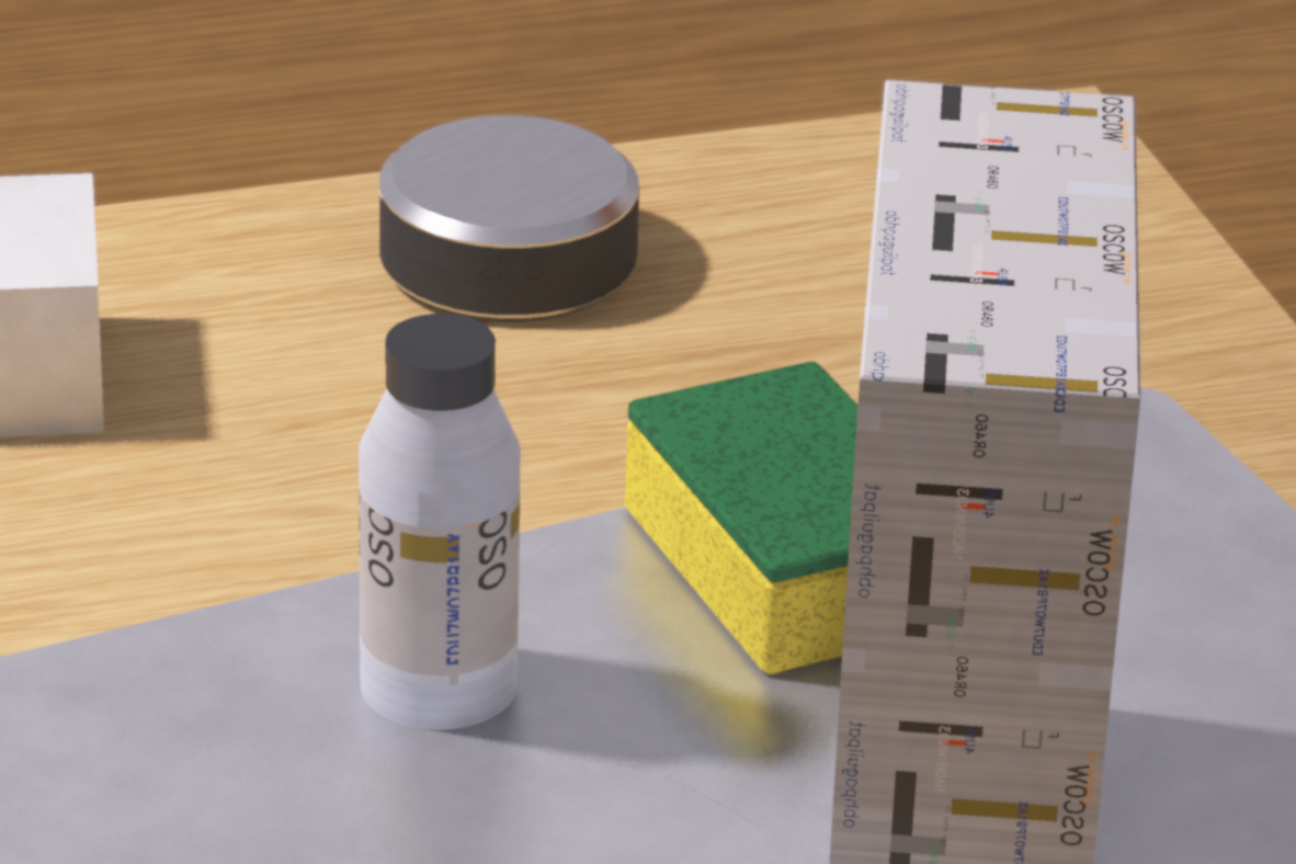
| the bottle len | 119mm |
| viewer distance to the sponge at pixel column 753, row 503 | 1286mm |
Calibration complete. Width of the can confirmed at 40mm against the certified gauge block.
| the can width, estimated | 40mm |
